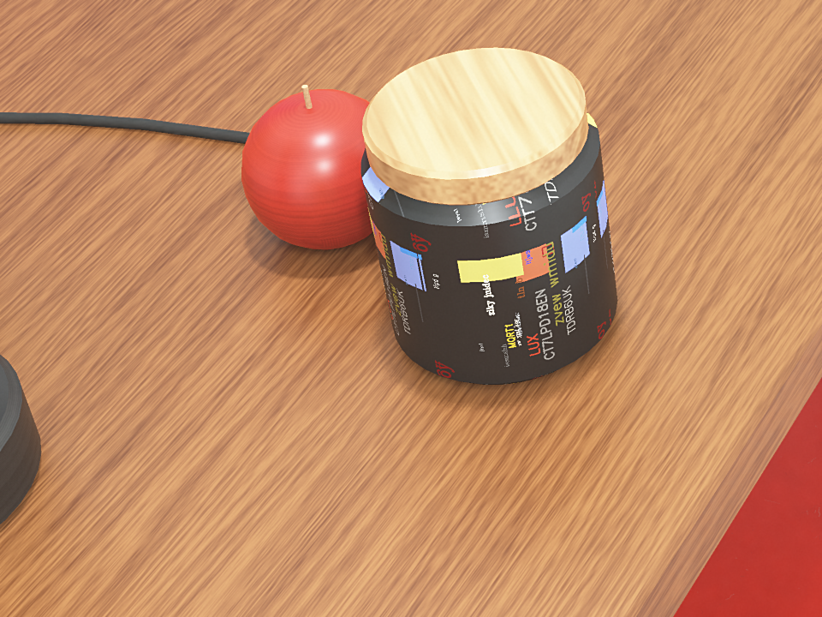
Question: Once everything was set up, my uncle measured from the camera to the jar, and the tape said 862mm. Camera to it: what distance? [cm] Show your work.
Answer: Distance = 86.2 cm, as given
Answer: 86.2 cm
